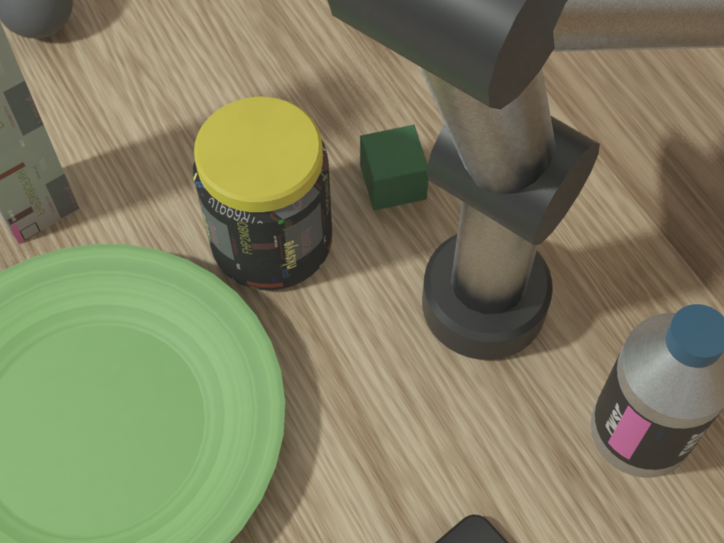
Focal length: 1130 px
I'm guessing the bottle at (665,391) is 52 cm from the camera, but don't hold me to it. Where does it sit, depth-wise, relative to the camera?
About 59.2 cm.
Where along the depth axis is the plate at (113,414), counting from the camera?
About 69.9 cm.
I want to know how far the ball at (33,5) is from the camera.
About 80.1 cm.
